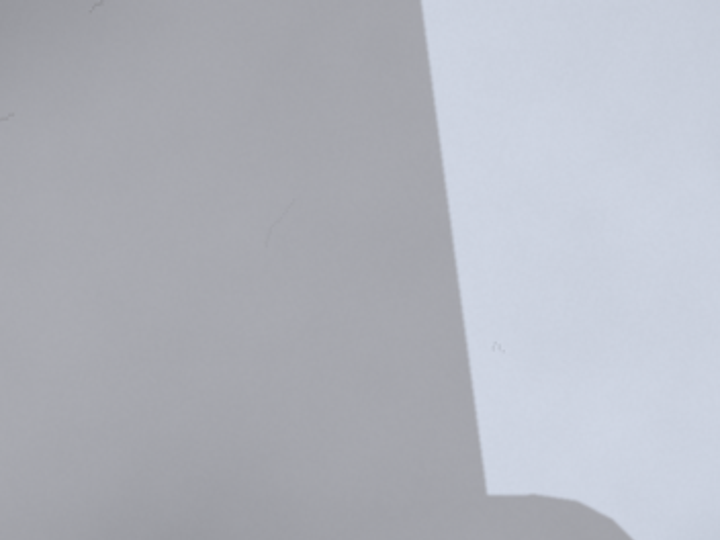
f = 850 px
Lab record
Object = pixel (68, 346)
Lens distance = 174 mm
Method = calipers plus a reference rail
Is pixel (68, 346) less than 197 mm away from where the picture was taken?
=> Yes
